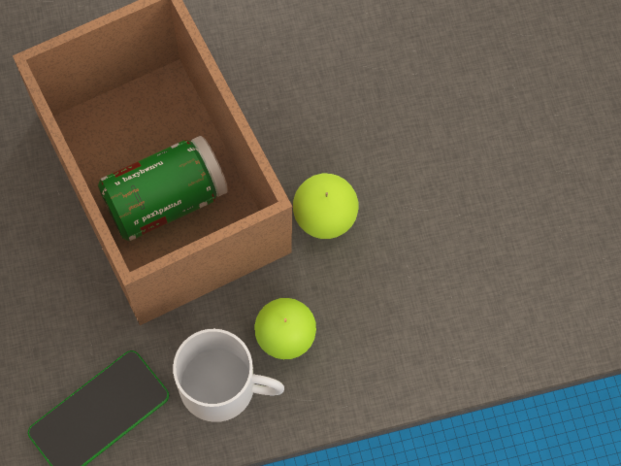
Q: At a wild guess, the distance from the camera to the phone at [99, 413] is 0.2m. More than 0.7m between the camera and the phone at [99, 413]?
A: Yes.
